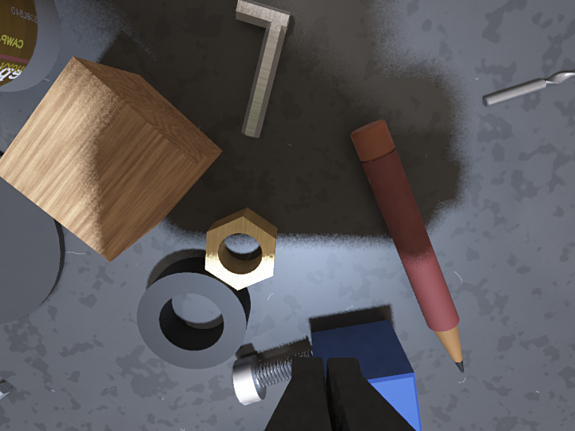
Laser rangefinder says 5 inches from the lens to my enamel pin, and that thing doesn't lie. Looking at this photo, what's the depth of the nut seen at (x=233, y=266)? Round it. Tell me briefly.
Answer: 7 inches from the camera.
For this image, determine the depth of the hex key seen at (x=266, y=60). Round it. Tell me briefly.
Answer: Around 6 inches.
